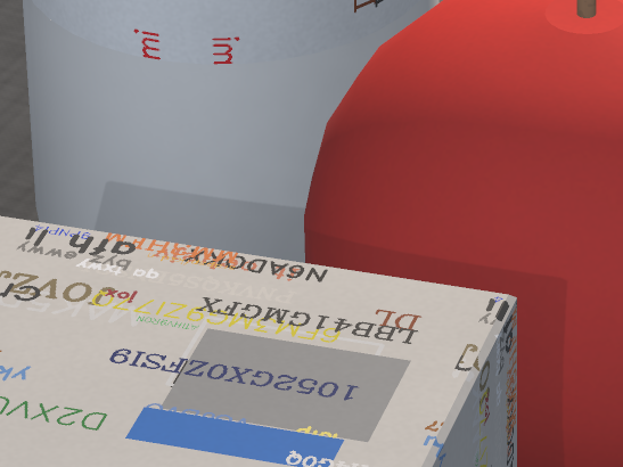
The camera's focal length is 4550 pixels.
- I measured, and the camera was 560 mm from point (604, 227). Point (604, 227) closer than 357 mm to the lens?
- no
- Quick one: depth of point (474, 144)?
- The camera is 566 mm from point (474, 144).
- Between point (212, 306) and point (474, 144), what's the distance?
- I get 62 mm.
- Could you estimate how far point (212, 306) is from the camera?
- That's 516 mm.
